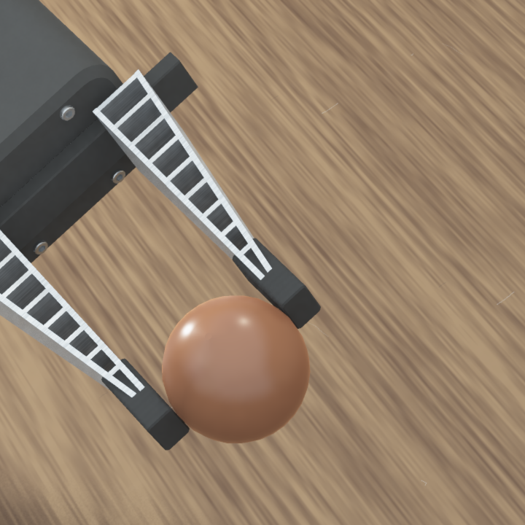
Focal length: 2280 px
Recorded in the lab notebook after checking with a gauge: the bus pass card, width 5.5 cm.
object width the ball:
4.2 cm
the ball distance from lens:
63.7 cm
